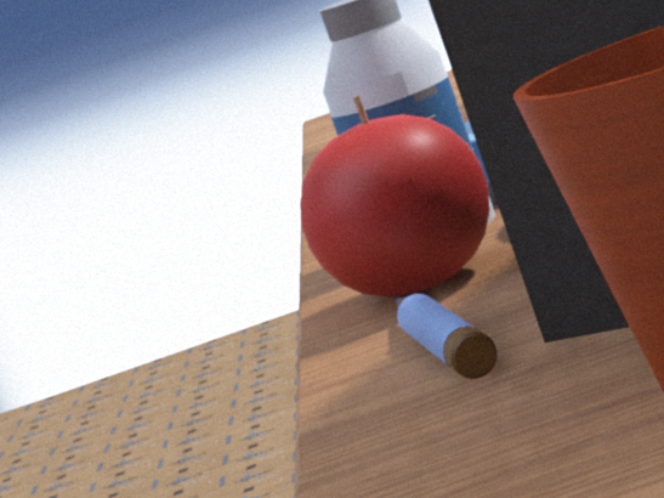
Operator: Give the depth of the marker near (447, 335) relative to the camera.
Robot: 55.7 centimetres.
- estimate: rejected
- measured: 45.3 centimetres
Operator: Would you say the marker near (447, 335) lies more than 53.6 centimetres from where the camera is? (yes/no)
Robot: No.
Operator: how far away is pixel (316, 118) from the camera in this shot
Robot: 111.8 centimetres.
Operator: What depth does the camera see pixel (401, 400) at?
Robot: 45.2 centimetres.
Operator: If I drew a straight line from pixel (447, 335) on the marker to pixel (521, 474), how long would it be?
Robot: 8.8 centimetres.
